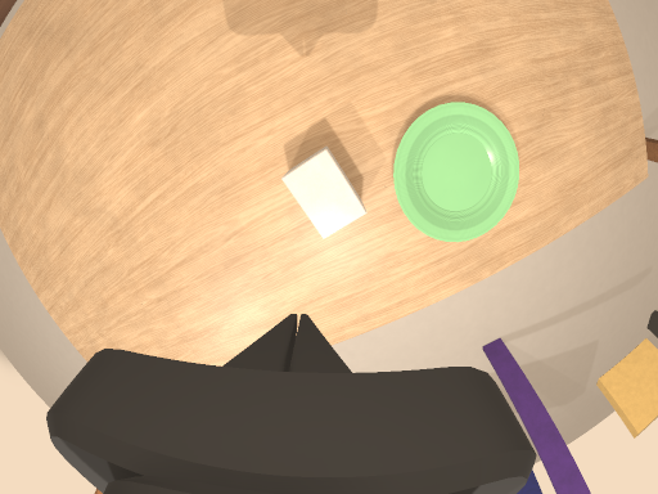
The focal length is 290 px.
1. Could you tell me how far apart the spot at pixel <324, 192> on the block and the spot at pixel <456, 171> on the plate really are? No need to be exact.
7 inches
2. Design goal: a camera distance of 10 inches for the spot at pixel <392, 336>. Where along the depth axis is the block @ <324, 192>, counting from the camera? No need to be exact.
11 inches
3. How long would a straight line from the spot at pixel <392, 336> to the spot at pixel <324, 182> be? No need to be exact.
47 inches
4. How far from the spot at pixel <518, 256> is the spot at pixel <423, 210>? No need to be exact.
7 inches
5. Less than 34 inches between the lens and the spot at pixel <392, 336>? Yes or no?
No
